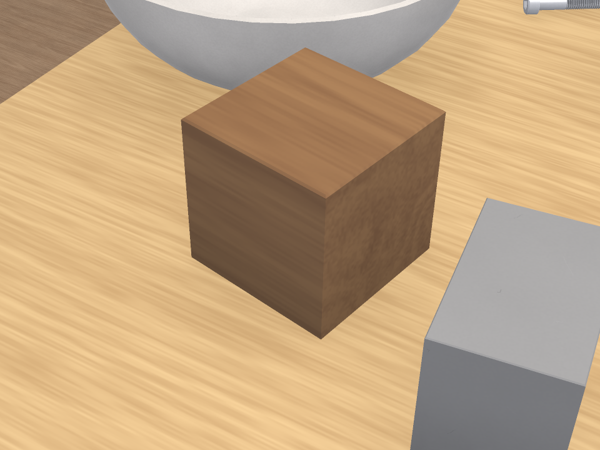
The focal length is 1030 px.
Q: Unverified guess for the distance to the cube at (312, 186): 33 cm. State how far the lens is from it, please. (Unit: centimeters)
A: 27.1
